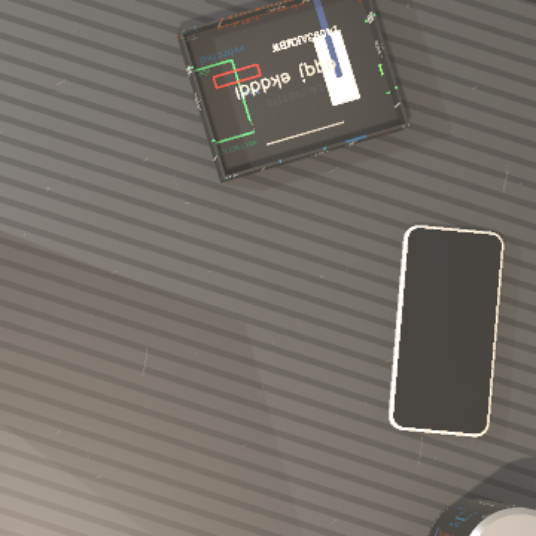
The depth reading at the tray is 1.2 m.
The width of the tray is 0.14 m.
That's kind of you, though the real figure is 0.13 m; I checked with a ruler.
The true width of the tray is 0.13 m.
